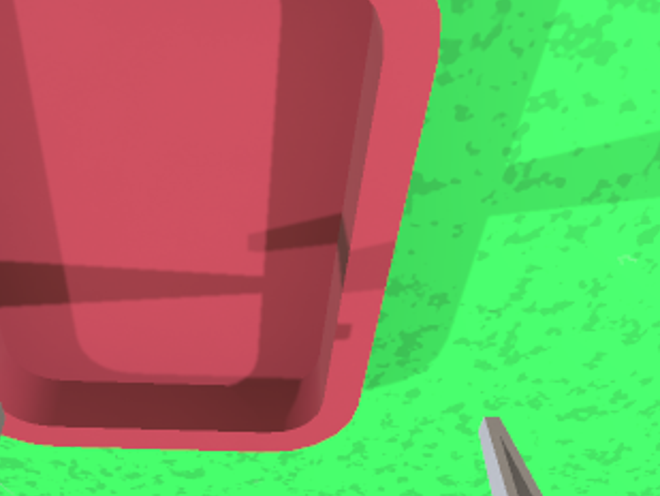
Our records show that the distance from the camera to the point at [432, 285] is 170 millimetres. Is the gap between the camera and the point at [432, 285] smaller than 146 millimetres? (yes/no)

No.

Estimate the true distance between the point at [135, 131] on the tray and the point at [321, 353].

About 70 millimetres.

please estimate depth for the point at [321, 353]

About 175 millimetres.

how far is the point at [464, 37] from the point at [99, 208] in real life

About 75 millimetres.

